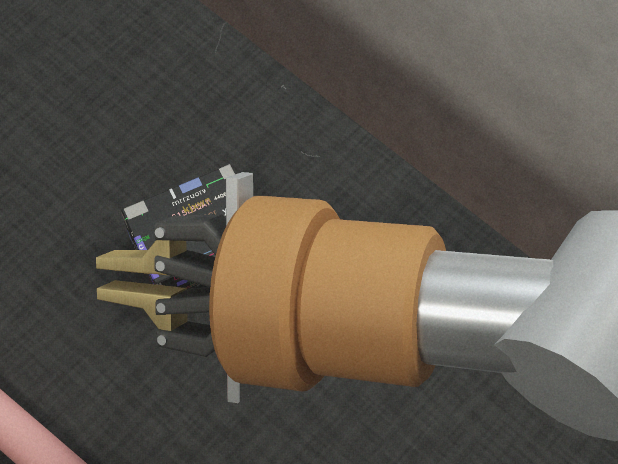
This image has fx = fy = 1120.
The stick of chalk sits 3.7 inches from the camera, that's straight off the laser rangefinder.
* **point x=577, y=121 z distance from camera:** 40.1 inches.
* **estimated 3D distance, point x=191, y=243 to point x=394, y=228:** 8.5 inches.
